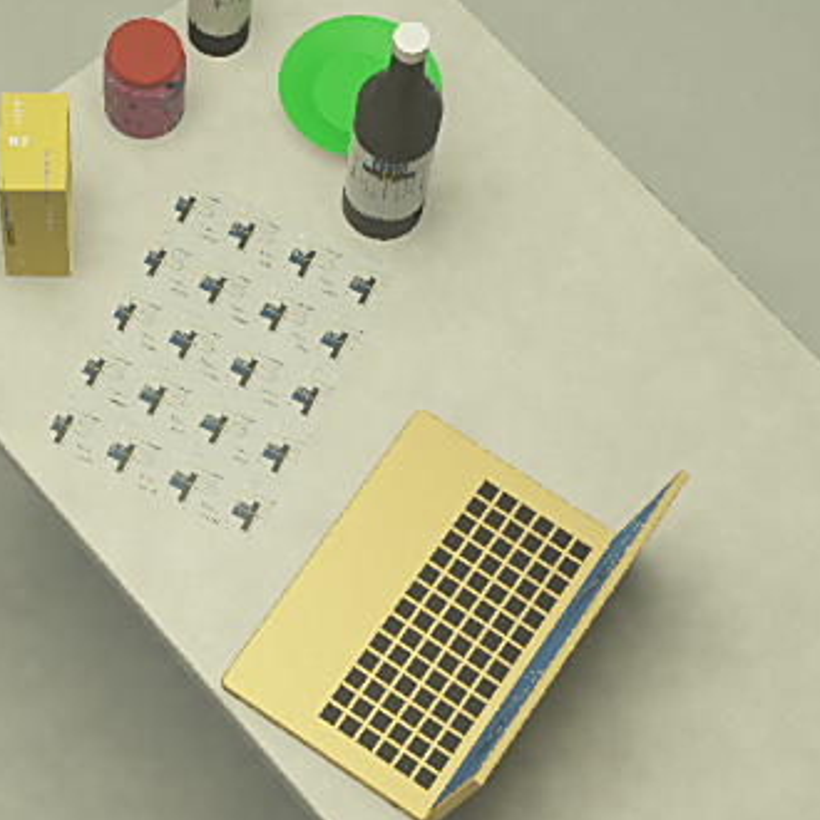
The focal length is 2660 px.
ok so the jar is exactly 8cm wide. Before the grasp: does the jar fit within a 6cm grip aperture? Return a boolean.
False
